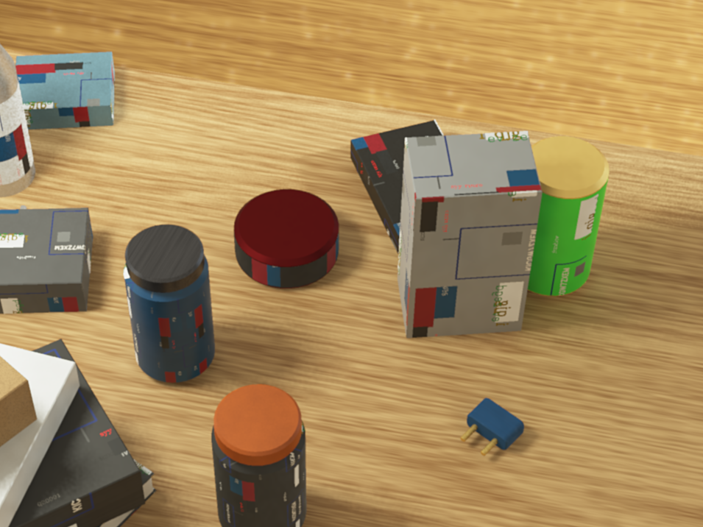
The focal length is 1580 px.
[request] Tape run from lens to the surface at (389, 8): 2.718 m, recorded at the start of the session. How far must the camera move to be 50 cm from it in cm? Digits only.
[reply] 221.8
